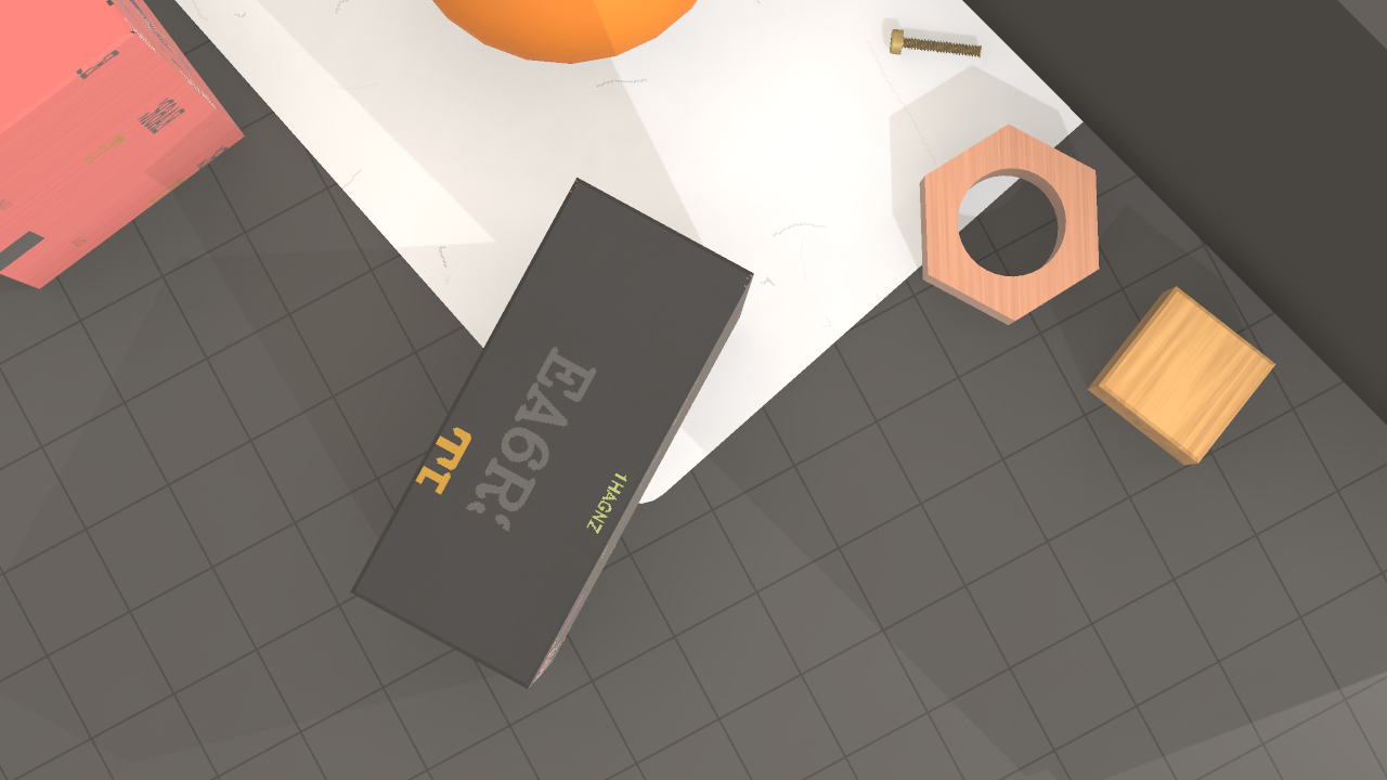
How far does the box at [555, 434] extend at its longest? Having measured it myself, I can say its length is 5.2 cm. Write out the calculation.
Real span = 5.2 cm (your figure)
There's nothing to calculate: the length is 5.2 cm.
